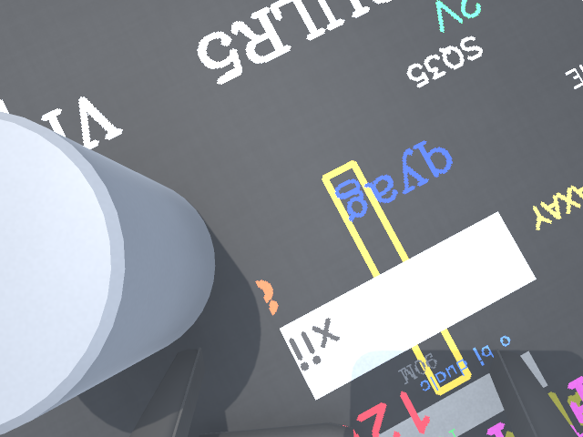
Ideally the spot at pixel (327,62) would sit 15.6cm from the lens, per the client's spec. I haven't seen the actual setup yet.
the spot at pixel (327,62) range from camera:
13.5cm
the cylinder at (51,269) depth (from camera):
7cm
